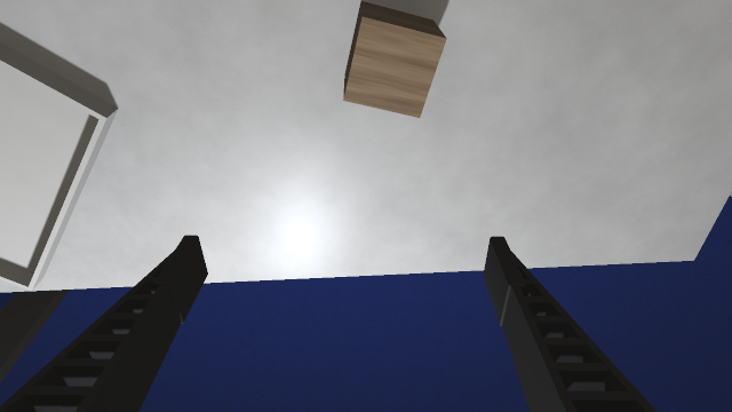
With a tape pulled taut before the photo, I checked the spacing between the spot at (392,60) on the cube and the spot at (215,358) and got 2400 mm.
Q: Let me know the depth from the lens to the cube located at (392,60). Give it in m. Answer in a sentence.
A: The camera is separated from the cube located at (392,60) by 0.326 m.
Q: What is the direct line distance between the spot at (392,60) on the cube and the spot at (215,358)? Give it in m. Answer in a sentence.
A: Measured in 3D, the distance from the spot at (392,60) on the cube to the spot at (215,358) is 2.4 m.
